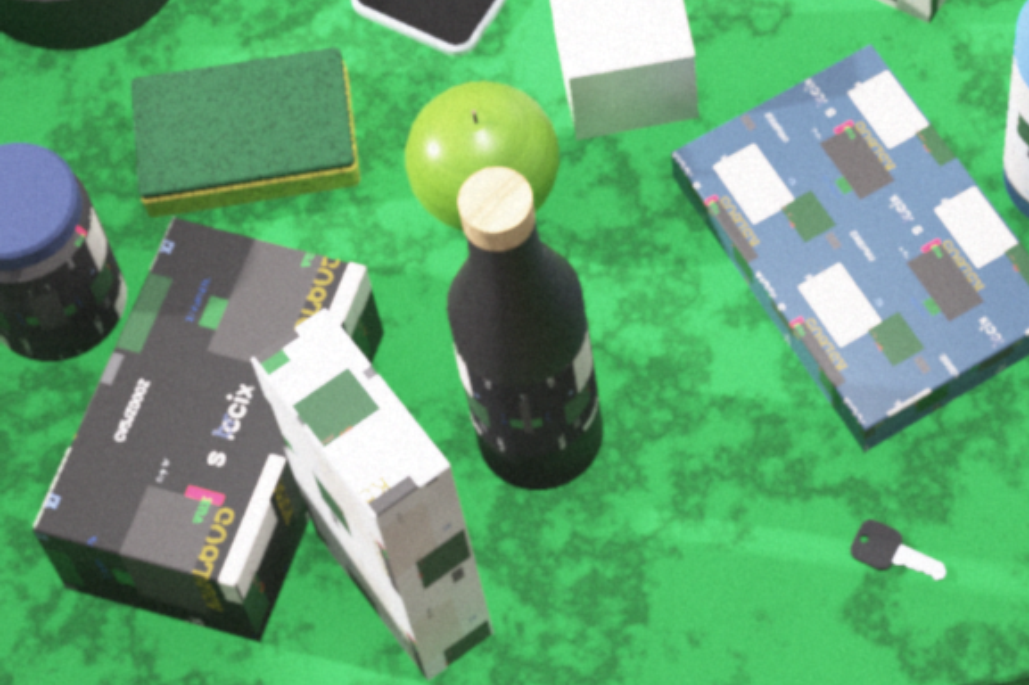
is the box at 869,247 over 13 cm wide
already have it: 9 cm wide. no
